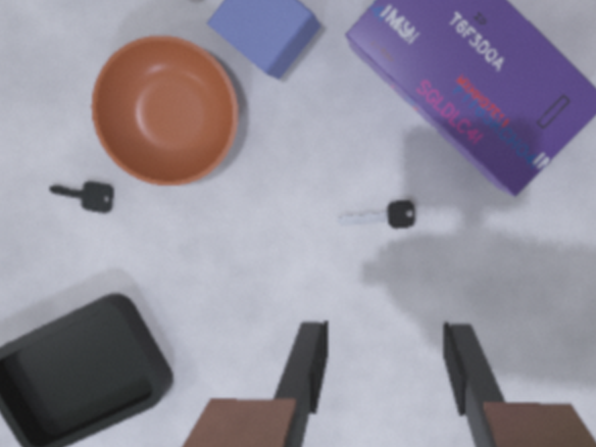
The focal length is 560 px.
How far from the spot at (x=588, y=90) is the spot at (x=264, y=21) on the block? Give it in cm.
Approximately 17.8 centimetres.
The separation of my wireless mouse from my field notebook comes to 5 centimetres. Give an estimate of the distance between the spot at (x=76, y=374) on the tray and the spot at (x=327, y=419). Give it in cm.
Approximately 17.7 centimetres.
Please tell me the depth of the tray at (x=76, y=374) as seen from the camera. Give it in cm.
Approximately 41.2 centimetres.
